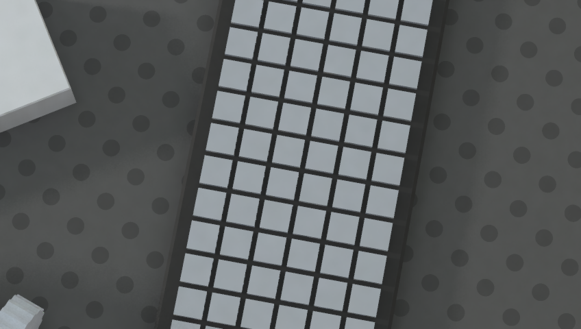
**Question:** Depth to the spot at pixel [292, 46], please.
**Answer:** 1.34 metres

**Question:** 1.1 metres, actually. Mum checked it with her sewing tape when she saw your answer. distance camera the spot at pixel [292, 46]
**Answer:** 1.1 metres

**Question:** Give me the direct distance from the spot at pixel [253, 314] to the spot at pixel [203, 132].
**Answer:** 0.09 metres

